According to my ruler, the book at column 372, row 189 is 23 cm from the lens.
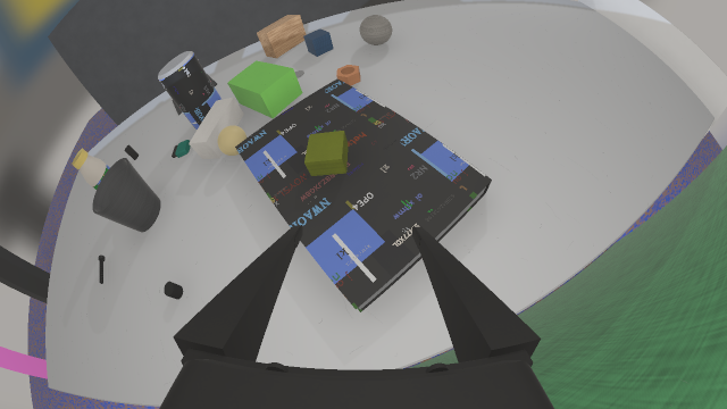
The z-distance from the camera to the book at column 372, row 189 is 23 cm.
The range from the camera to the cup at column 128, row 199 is 23 cm.
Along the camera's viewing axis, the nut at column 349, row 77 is 34 cm out.
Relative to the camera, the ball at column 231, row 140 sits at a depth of 29 cm.
